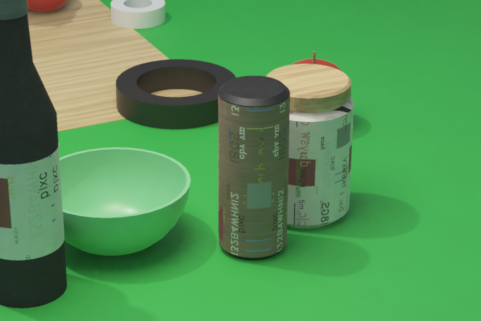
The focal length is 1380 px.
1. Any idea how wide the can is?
Around 5 centimetres, I'd say.
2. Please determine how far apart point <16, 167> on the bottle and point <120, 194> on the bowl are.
Roughly 19 centimetres.
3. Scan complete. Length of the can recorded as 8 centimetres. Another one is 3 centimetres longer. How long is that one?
Going by the figure you gave, it's 11 centimetres.
